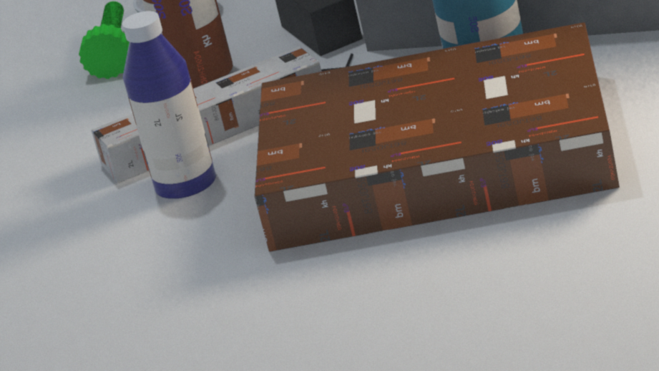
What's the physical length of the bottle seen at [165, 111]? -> 0.16 meters
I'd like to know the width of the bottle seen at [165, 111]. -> 0.05 meters
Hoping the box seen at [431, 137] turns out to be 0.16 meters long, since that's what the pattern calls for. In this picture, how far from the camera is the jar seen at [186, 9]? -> 1.98 meters
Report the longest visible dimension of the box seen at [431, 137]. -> 0.28 meters
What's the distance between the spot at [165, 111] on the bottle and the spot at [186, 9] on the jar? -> 0.19 meters
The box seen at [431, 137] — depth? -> 1.75 meters
